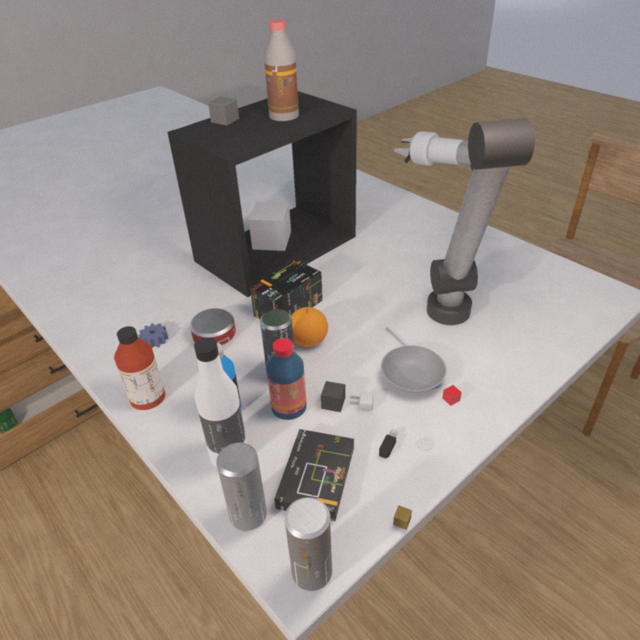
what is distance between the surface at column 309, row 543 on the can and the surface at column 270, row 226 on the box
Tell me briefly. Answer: Somewhere around 78.7 centimeters.
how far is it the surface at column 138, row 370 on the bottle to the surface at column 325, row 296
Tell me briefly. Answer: 43.7 centimeters or so.
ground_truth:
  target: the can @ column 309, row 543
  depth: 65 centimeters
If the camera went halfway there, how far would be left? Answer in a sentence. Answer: Going by the figure you gave, it's 32.5 centimeters.
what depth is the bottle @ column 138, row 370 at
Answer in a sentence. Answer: That's 91.8 centimeters.
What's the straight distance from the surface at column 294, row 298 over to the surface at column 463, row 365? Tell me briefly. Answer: 34.4 centimeters
